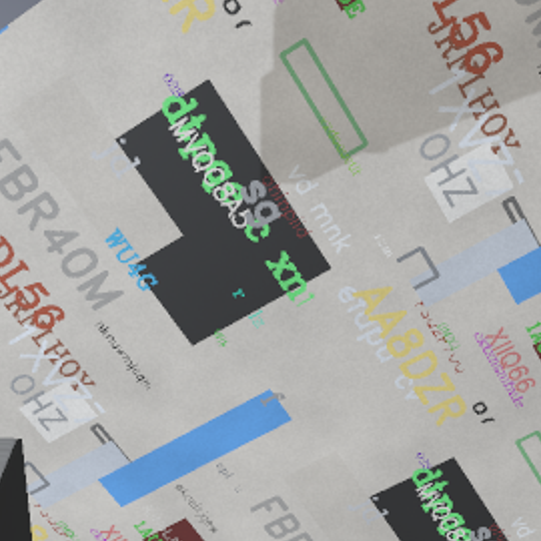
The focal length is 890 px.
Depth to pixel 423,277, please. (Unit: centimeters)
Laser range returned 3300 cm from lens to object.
I think there's been a mix-up: it looks like 22.8 cm, not 3300 cm.
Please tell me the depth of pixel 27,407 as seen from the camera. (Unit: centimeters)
24.2 cm
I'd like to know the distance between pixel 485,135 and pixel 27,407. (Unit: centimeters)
14 cm
